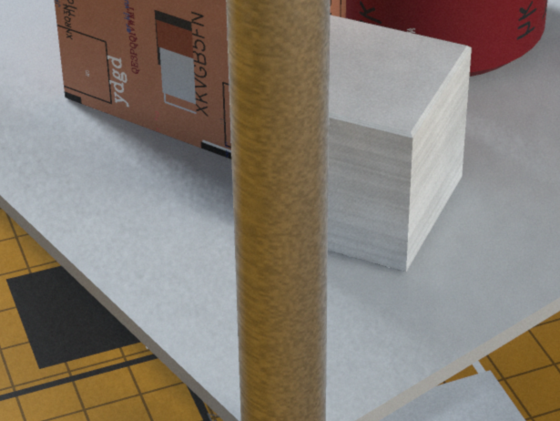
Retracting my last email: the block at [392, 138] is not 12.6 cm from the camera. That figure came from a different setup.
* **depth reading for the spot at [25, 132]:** 52.6 cm
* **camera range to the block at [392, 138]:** 43.8 cm
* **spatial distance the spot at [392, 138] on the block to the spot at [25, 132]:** 14.6 cm
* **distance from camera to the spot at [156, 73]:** 50.8 cm
